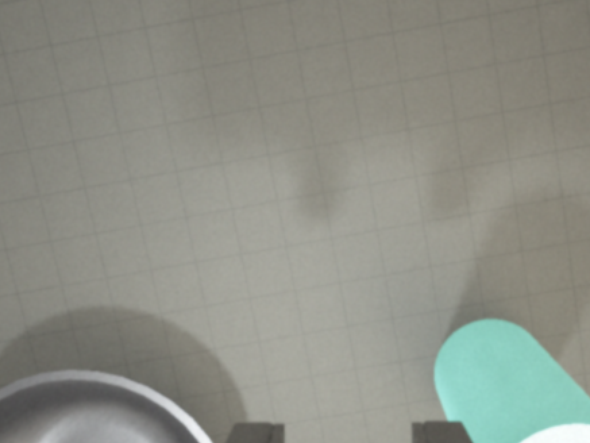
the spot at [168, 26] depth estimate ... 20.8 centimeters
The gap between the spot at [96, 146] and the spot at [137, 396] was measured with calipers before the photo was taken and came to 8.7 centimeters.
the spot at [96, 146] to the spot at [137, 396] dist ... 8.7 centimeters
